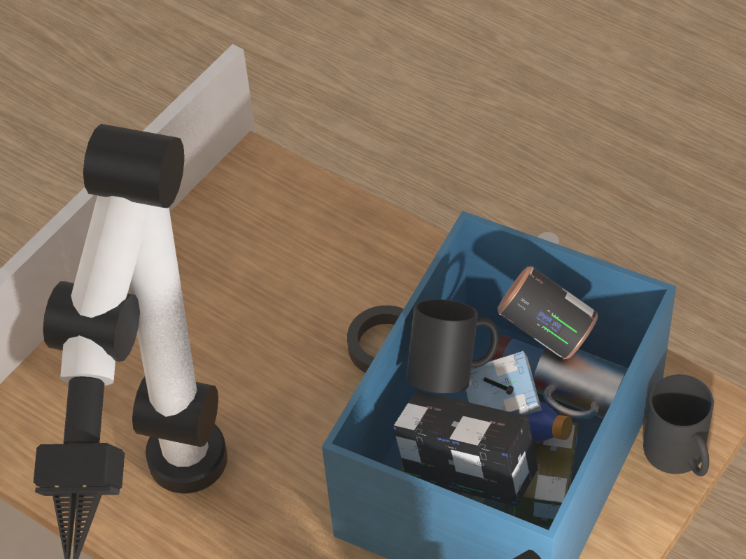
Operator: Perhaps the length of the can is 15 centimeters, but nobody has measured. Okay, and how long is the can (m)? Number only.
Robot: 0.11
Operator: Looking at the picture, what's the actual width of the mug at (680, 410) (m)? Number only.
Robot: 0.08
